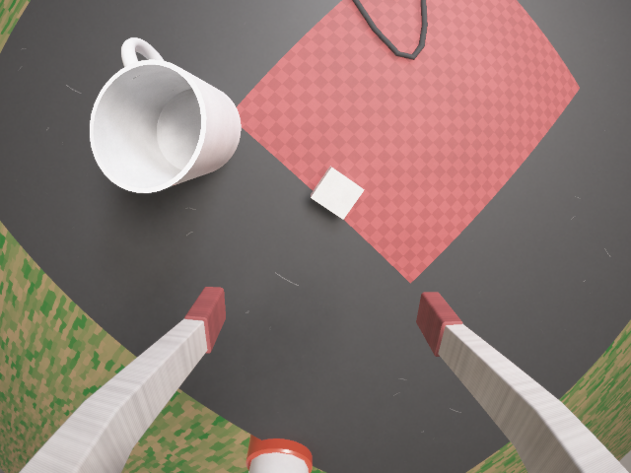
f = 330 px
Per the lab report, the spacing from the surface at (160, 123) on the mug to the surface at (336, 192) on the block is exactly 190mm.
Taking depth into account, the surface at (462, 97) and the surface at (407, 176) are 106mm apart.
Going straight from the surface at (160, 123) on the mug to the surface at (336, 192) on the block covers 190mm.
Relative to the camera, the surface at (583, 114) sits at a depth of 301mm.
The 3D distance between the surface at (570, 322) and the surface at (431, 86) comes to 401mm.
